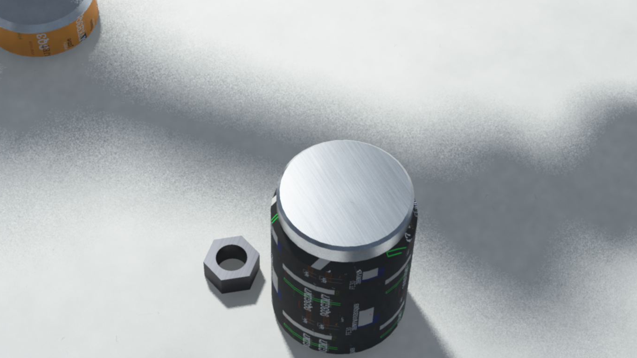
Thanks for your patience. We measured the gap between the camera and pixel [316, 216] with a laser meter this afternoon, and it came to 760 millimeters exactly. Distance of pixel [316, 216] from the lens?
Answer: 760 millimeters.
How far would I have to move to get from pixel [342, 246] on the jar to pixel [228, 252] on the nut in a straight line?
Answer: I get 148 millimeters.
